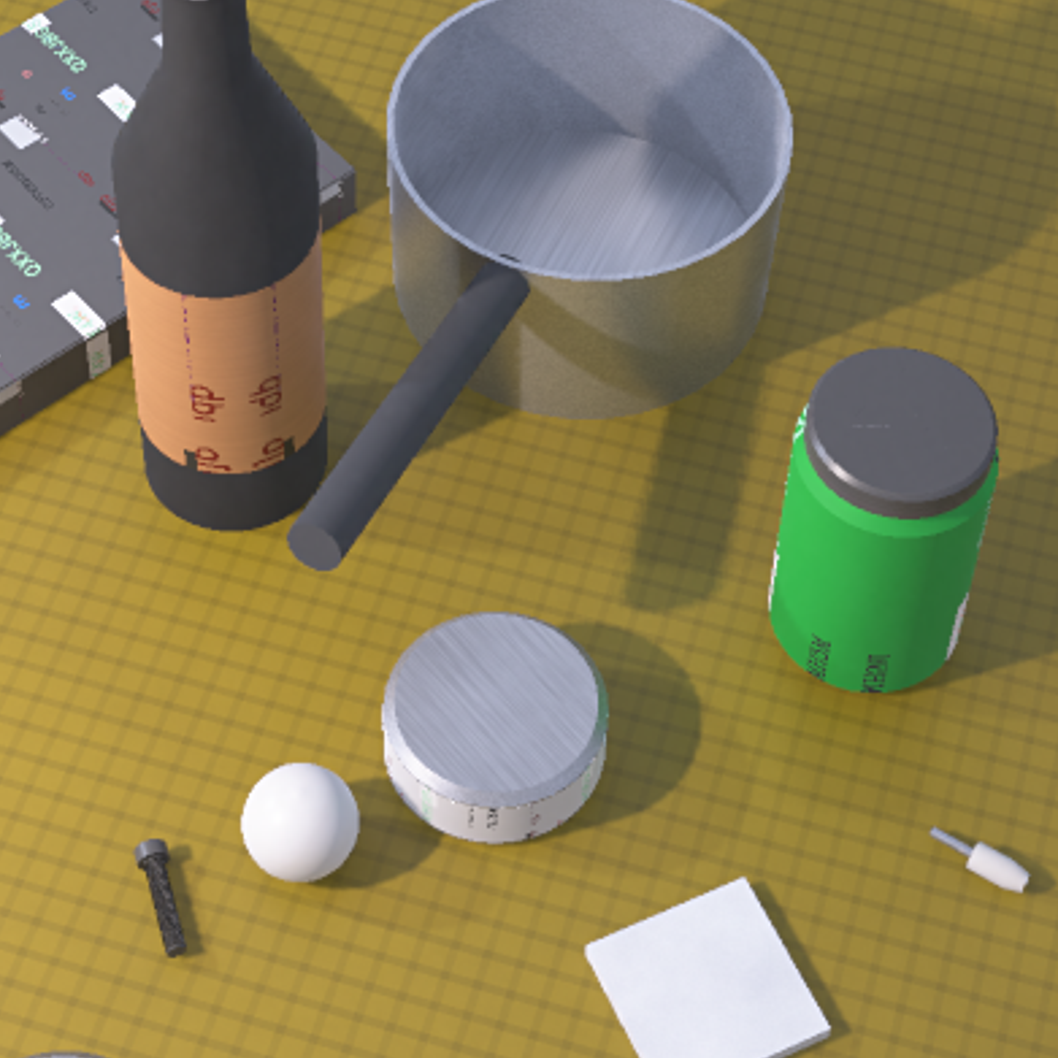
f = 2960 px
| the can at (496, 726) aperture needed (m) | 0.082 |
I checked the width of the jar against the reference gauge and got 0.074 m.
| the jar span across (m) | 0.074 |
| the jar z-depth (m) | 1.083 |
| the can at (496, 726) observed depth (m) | 1.111 |
